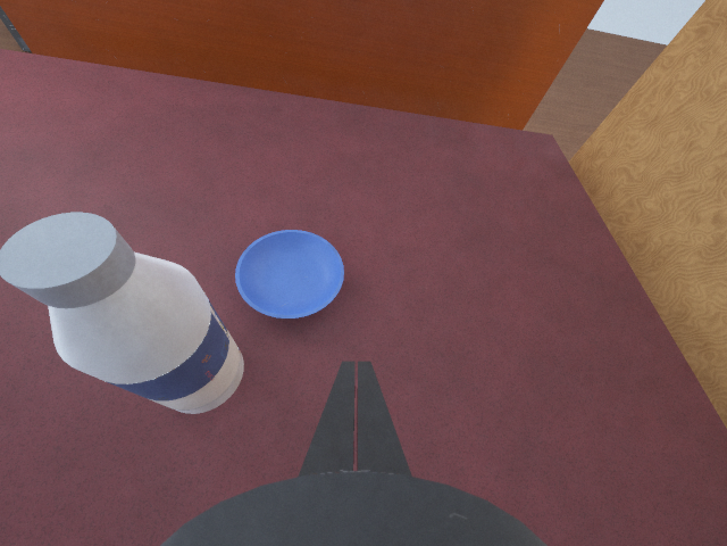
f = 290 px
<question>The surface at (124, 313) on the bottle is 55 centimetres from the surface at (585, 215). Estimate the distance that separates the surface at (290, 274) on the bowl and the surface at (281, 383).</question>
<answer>10.8 centimetres.</answer>
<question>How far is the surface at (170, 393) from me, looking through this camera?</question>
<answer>17.4 centimetres.</answer>
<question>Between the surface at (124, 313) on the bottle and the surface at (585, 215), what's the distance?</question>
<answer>55 centimetres.</answer>
